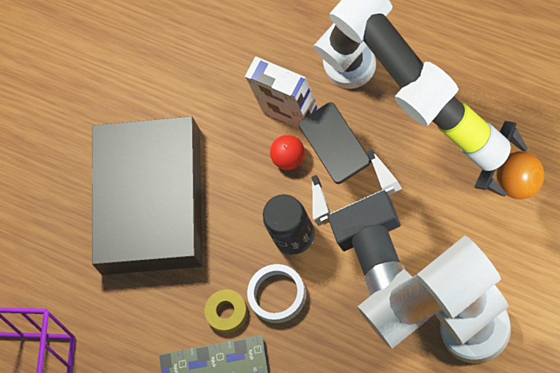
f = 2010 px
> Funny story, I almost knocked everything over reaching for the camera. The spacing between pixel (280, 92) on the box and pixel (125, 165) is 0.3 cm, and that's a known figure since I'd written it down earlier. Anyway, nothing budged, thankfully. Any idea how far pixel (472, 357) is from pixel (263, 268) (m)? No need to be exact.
0.4 metres.
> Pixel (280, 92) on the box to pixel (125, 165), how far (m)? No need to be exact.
0.3 cm can't be right. It looks like about 0.3 metres.
